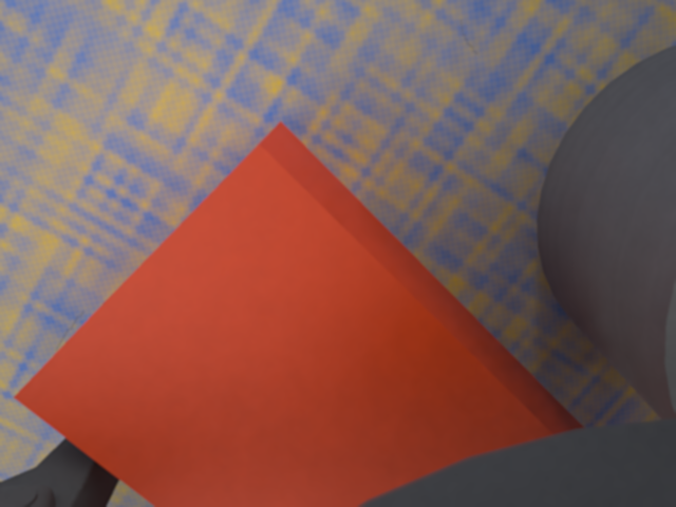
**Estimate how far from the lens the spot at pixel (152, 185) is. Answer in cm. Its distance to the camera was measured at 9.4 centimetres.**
9.4 centimetres

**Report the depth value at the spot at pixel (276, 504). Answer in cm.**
about 8 centimetres

